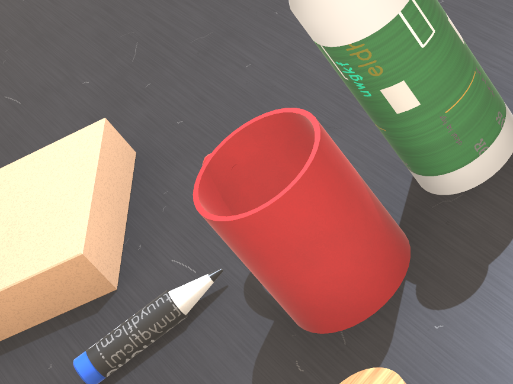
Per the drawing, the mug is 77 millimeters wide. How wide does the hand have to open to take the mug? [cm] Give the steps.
Physical size = 7.7 cm (your figure)
So the width is 7.7 cm.
